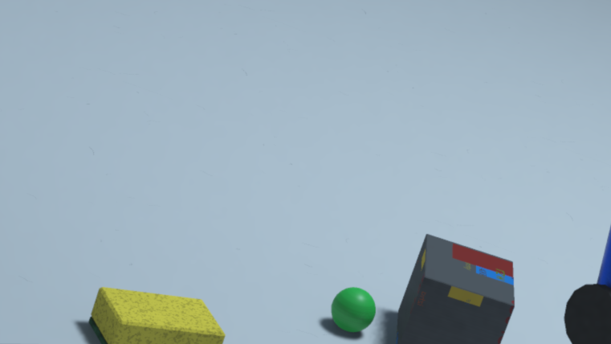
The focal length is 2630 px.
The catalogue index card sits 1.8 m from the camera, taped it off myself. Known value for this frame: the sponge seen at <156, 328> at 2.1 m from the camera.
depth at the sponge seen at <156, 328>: 2.1 m.
